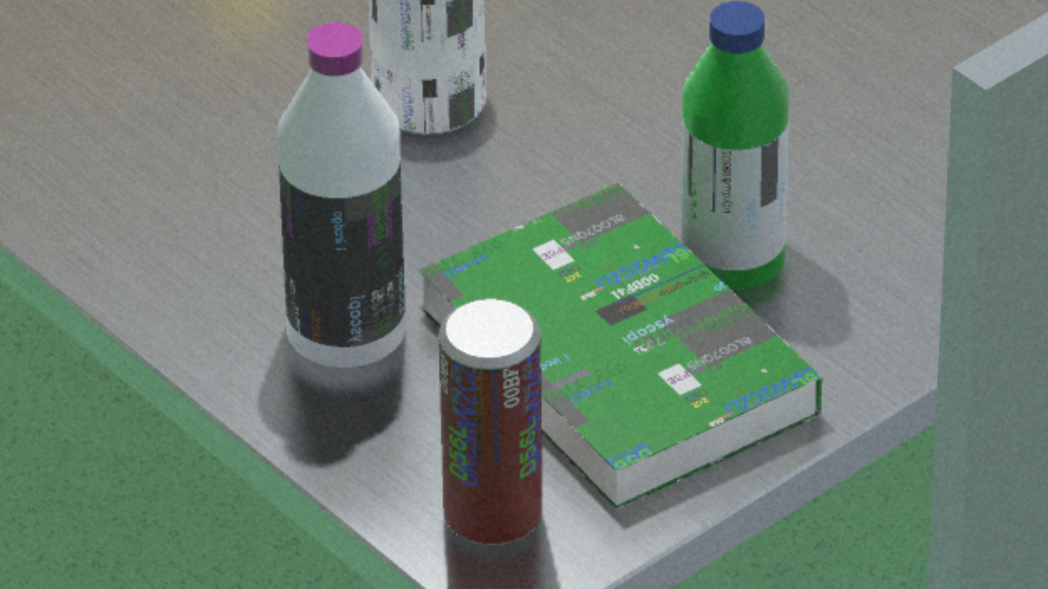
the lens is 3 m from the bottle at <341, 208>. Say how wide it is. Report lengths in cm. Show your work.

Distance ≈ 300.0 cm (your figure)
Opposite edges: (280, 197), (400, 192)
Size in pixels = √((400 − 280)² + (197 − 192)²) = 120 px
Focal length ≈ 5630 px
Actual size = distance × size in pixels / focal length = 300.0 × 120 / 5630 = 6.4 cm
